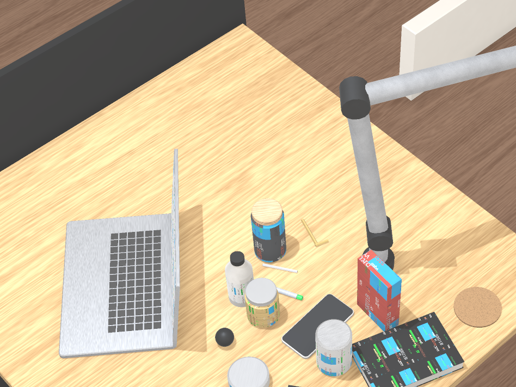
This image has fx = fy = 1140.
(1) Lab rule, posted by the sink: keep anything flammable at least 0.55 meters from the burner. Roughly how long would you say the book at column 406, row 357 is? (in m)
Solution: It's 0.2 meters long.
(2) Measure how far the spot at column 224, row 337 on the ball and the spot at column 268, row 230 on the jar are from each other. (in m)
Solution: Looks like 0.25 meters.
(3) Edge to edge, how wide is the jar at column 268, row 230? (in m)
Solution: Looks like 0.07 meters.
